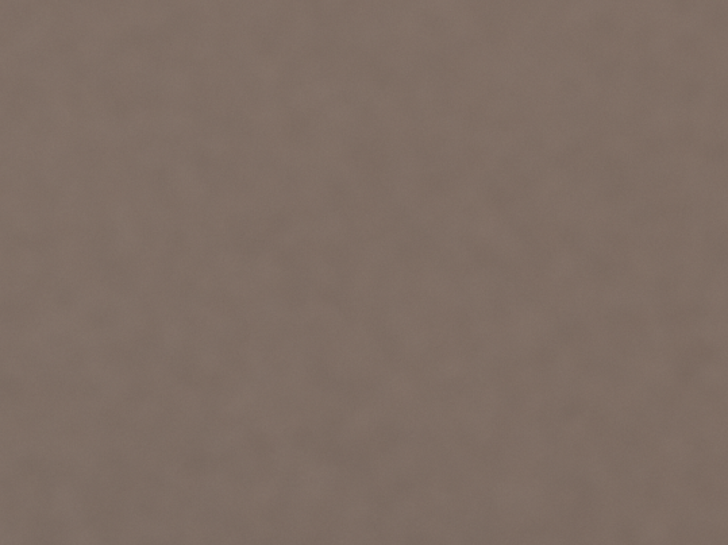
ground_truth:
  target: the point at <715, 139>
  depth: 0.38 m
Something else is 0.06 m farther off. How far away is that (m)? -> 0.44 m
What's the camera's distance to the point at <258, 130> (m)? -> approx. 0.363 m
